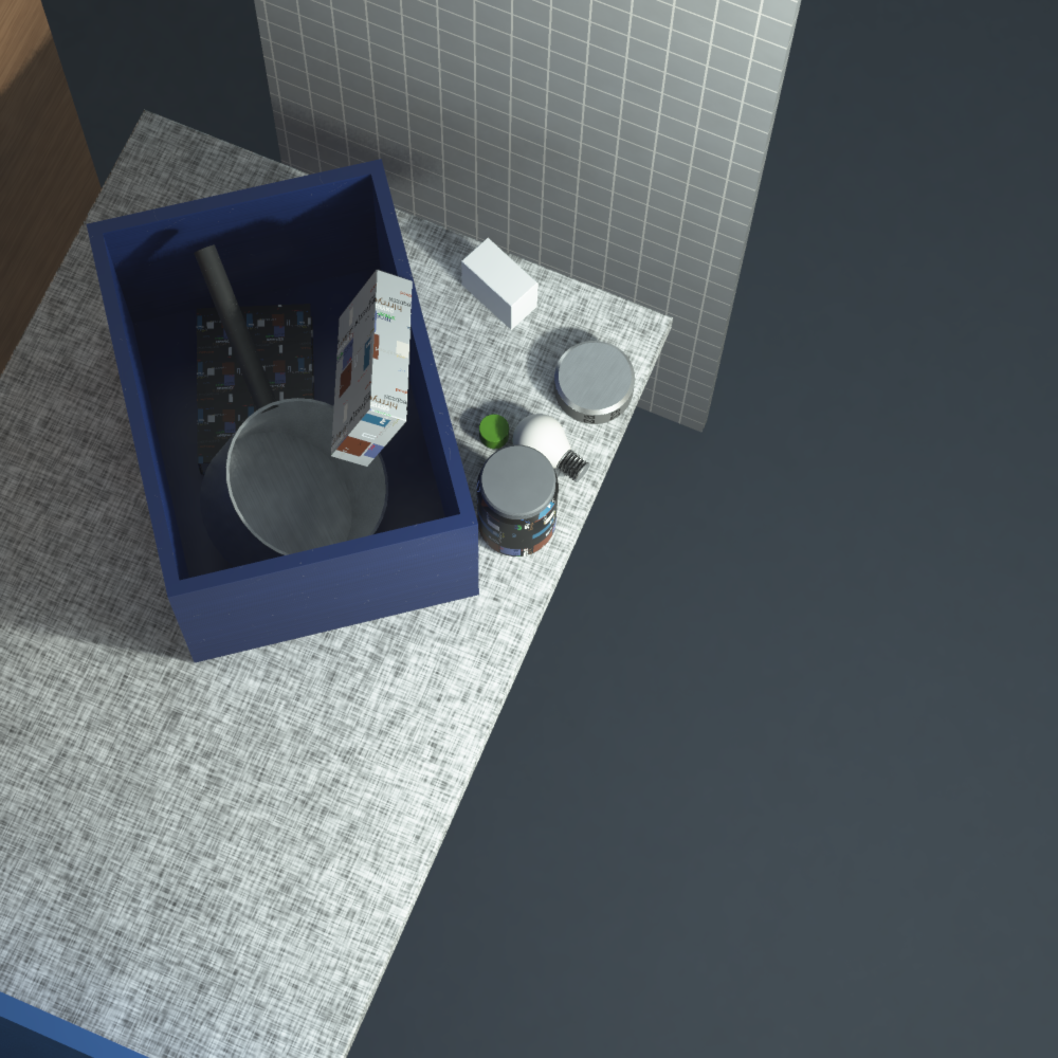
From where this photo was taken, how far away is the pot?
2.53 meters
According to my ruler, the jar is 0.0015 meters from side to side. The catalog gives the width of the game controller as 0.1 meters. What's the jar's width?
It looks closer to 0.08 meters, so I'd double-check that 0.0015 meters.
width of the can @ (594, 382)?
0.08 meters
